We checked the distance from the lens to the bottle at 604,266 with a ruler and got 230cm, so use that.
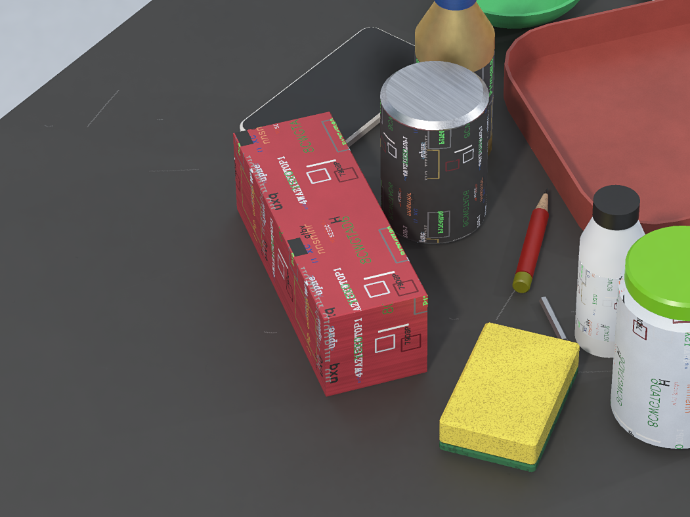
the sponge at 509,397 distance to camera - 229cm
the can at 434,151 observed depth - 240cm
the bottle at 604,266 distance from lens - 230cm
